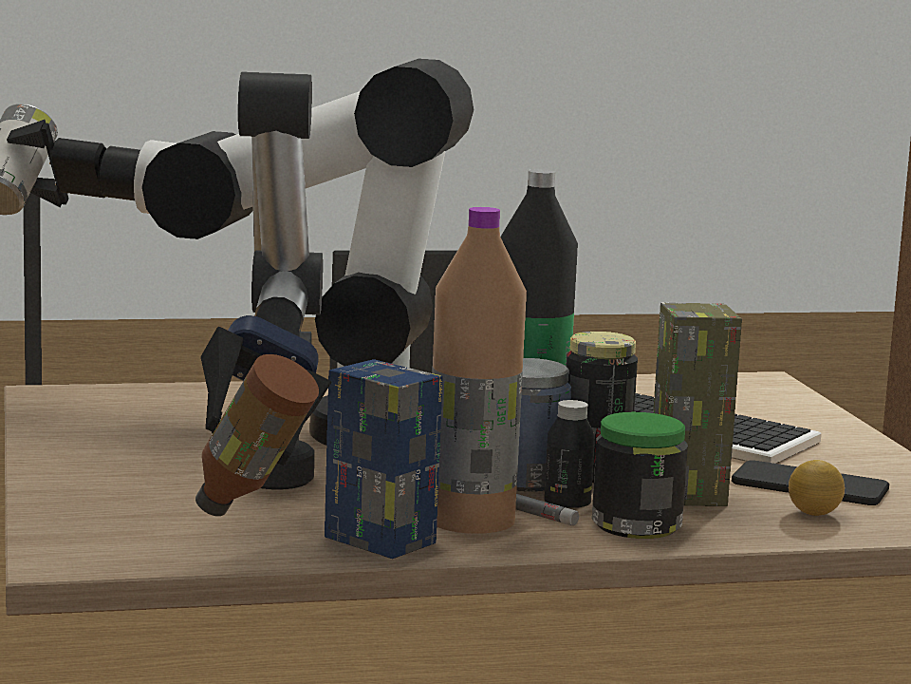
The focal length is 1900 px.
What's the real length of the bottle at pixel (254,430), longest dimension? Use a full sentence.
The true length of the bottle at pixel (254,430), not its pixel size, is 0.15 meters.
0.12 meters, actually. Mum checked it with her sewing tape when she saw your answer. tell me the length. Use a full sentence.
Along its longest axis, the bottle at pixel (254,430) measures 0.12 meters.
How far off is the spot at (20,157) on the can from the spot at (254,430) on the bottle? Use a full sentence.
Measured point to point, the spot at (254,430) on the bottle and the spot at (20,157) on the can are 0.56 meters apart.
